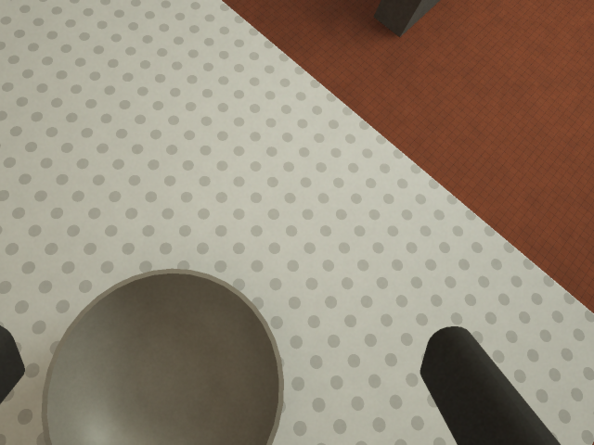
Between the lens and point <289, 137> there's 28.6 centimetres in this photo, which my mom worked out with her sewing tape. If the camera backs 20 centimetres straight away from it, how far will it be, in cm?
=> 48.6
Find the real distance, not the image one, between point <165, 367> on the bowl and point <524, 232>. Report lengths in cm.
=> 126.1
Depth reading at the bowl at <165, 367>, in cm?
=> 21.7
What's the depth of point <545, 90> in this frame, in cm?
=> 135.4
